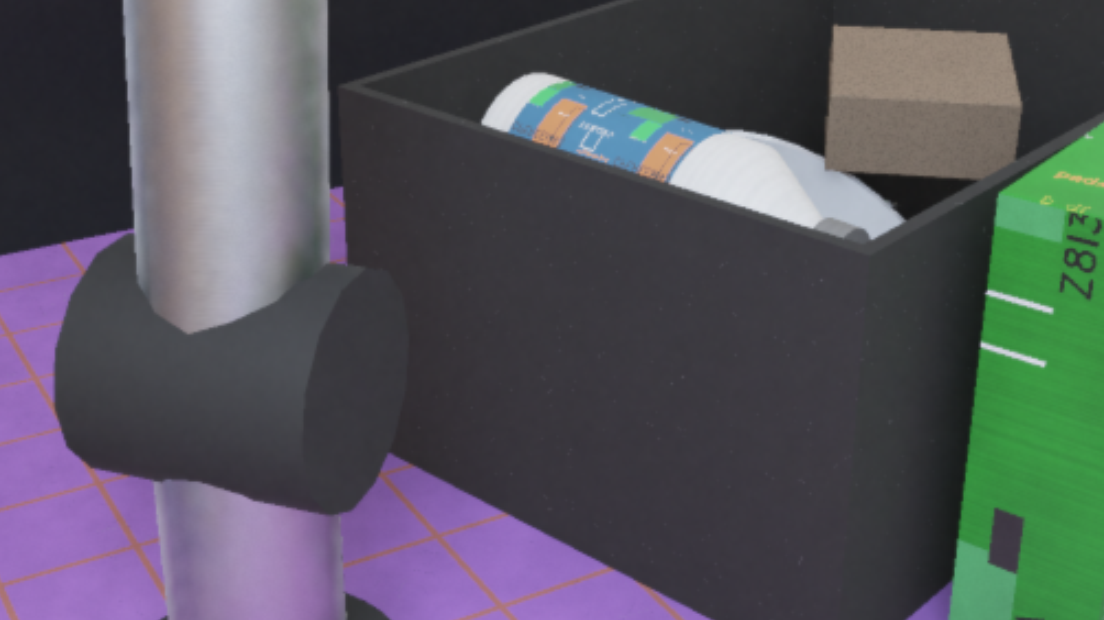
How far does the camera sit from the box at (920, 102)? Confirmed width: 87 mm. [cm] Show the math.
Real size = 8.7 cm (given)
Endpoints: (827, 97), (1020, 108)
Size in pixels = √((1020 − 827)² + (108 − 97)²) = 193 px
Focal length ≈ 1630 px
Depth = focal length × real size / size in pixels = 1630 × 8.7 / 193 = 73.5 cm
